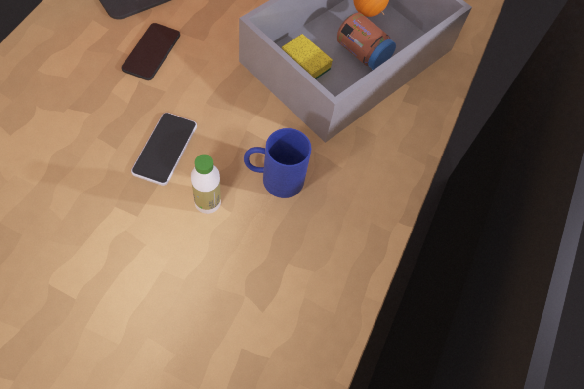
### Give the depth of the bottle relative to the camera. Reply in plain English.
The distance between the lens and the bottle is 90.3 cm.

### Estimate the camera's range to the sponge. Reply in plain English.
The distance from the camera to the sponge is 113.3 cm.

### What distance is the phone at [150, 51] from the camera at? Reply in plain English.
Along the camera's viewing axis, the phone at [150, 51] is 114.8 cm out.

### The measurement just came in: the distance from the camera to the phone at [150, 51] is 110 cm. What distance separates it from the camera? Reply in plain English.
The distance from the camera to the phone at [150, 51] is 110 cm.

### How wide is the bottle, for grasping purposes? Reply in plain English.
In reality, the bottle is 4.3 cm wide.

